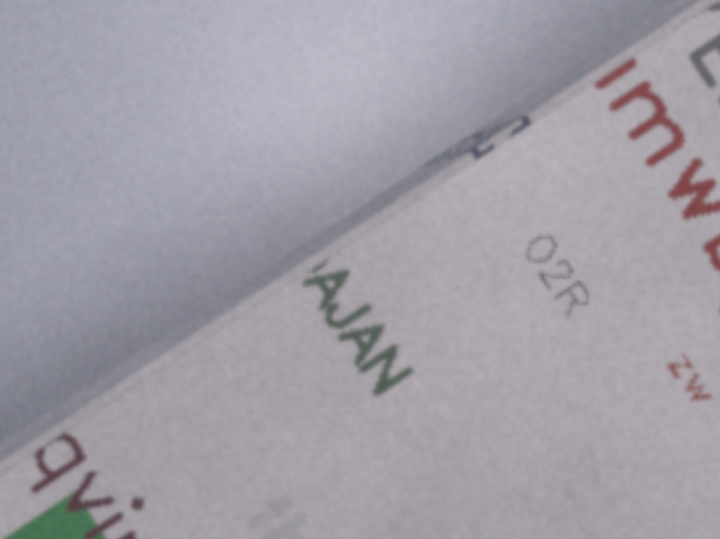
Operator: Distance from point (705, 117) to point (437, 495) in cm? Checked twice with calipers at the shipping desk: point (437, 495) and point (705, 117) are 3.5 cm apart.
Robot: 3.5 centimetres
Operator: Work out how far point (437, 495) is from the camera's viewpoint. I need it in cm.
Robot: 10 centimetres
